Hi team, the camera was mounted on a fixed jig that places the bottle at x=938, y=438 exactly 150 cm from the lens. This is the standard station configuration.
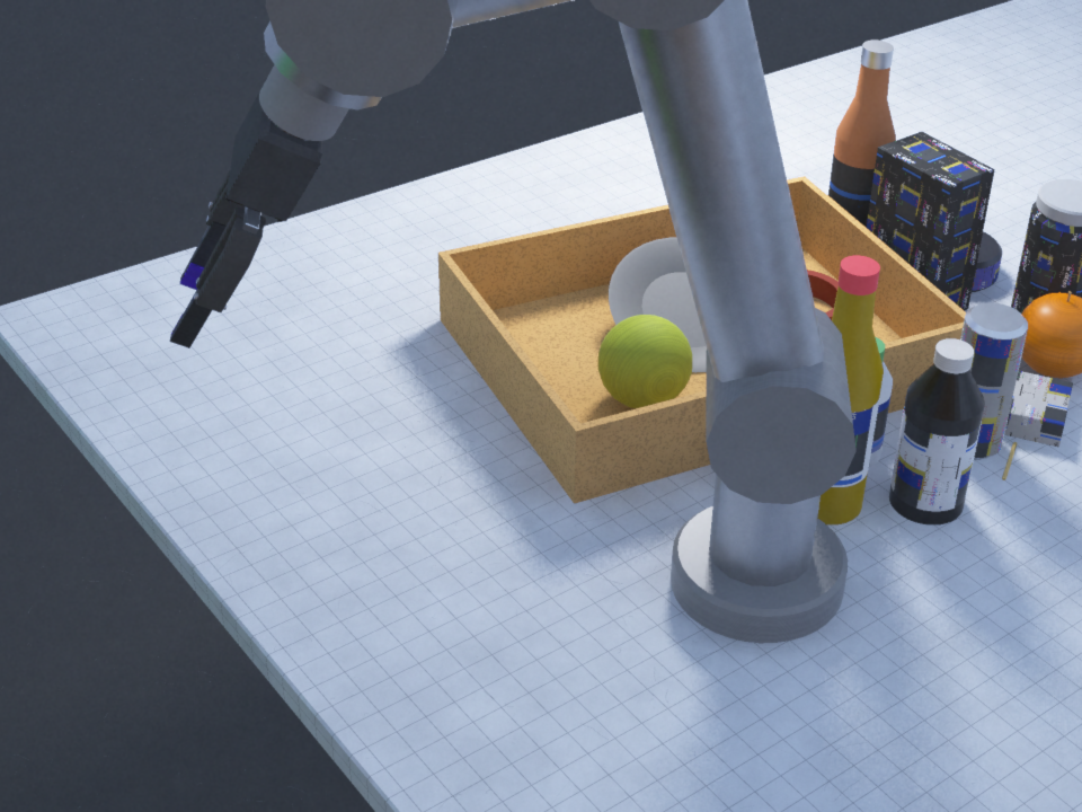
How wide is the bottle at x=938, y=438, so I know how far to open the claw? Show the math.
Distance = 150.0 cm (your figure)
Opposite edges: (901, 424), (977, 439)
Apparent size = √((977 - 901)² + (439 - 424)²) = 77 px
Focal length ≈ 1630 px
True size = distance × apparent size / focal length = 150.0 × 77 / 1630 = 7.1 cm
